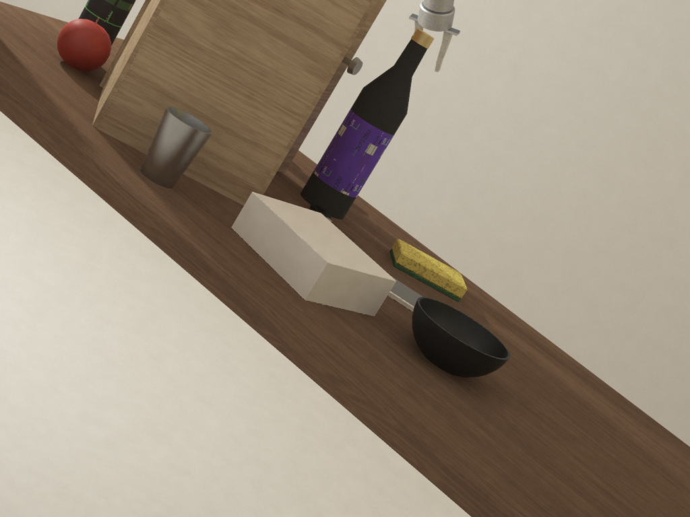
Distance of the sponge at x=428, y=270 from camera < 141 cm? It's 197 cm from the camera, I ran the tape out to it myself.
nope

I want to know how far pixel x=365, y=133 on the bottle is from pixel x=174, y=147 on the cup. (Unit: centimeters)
approx. 41 cm

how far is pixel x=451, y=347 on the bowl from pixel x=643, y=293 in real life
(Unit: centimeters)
approx. 326 cm

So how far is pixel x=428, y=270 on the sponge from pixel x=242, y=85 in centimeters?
approx. 41 cm

